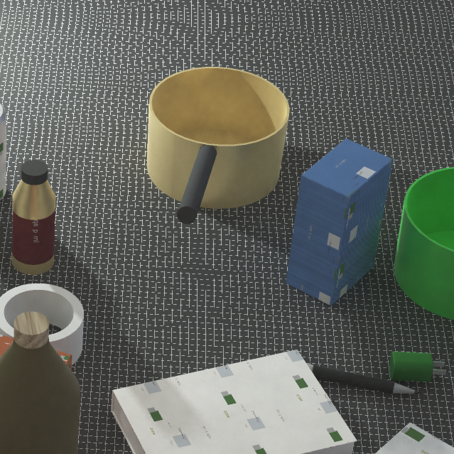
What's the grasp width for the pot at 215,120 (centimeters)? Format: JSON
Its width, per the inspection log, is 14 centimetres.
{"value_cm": 14}
